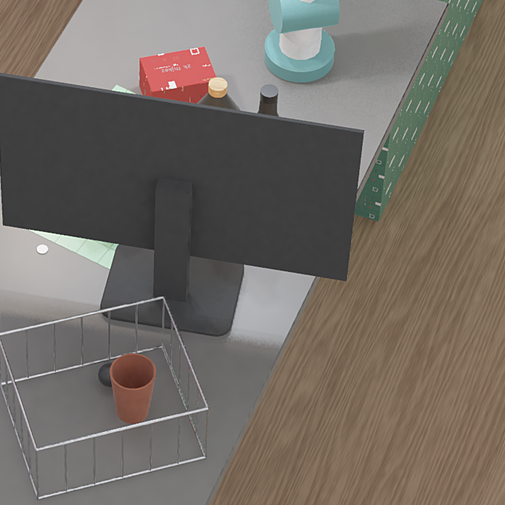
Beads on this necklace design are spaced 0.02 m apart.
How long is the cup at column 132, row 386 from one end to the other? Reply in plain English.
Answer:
The overall length of the cup at column 132, row 386 works out to 0.11 m.
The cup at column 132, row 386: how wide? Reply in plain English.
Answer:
In reality, the cup at column 132, row 386 is 0.06 m wide.
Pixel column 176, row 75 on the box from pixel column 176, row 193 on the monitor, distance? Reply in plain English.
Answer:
Measured point to point, pixel column 176, row 75 on the box and pixel column 176, row 193 on the monitor are 0.5 m apart.
